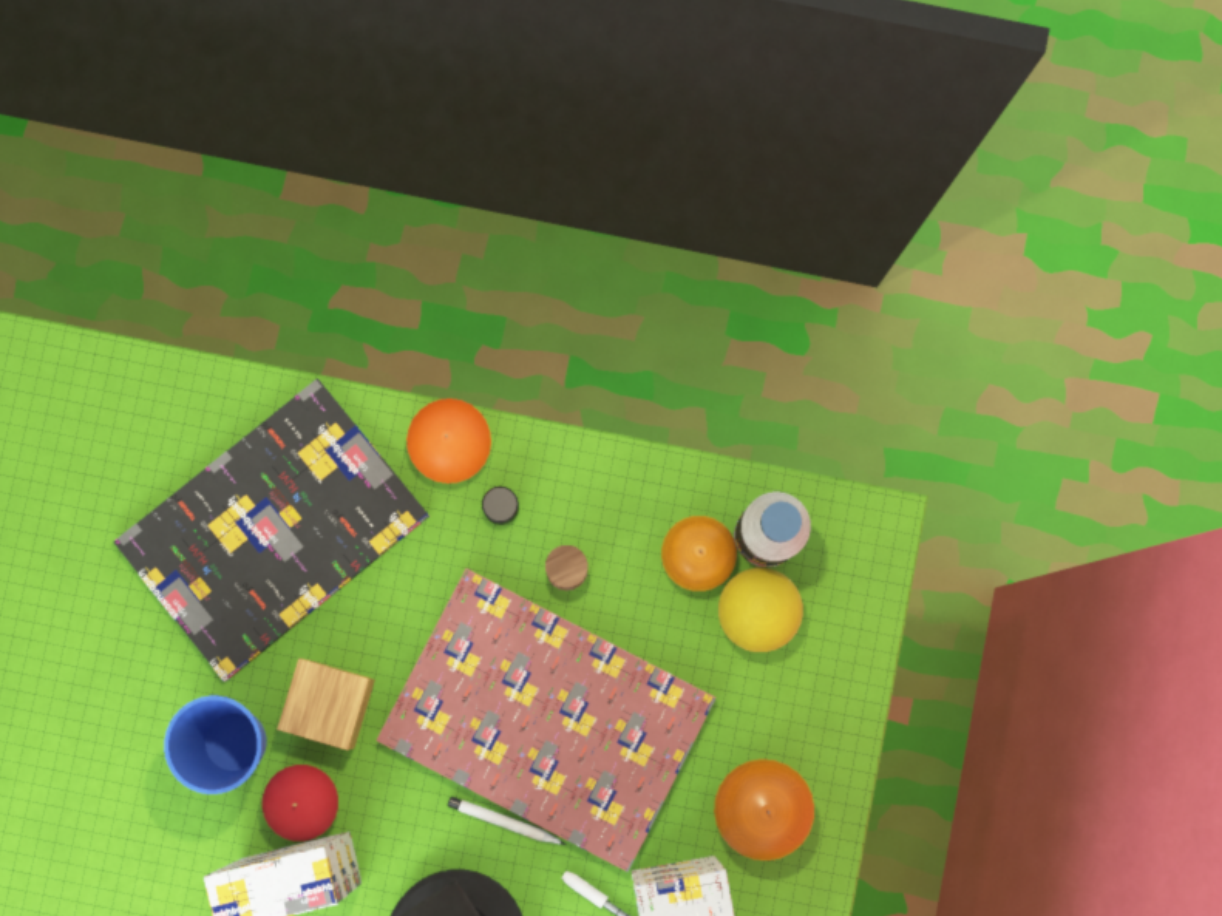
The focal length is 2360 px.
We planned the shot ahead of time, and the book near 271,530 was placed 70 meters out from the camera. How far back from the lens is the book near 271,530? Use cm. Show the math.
70 meters can't be right, so I'll go by the picture.
Real size ≈ 14.2 cm
Edges: (216, 461), (326, 598)
Apparent size = √((326 − 216)² + (598 − 461)²) = 176 px
Distance from the camera = focal length × real size / apparent size = 2360 × 14.2 / 176 = 190.4 cm
